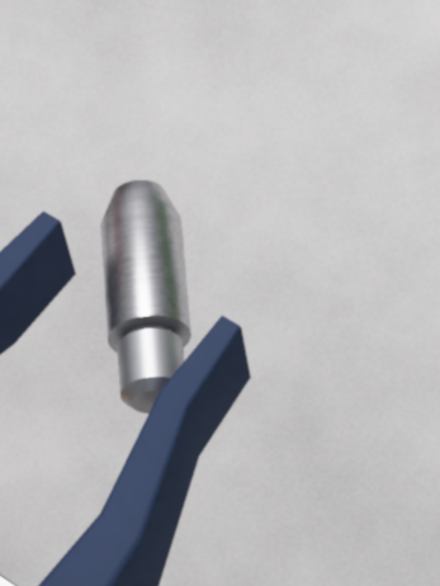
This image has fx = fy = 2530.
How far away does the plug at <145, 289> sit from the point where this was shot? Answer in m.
0.473 meters
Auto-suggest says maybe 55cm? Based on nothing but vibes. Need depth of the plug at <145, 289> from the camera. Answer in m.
0.473 meters
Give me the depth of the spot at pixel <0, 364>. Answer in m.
0.617 meters
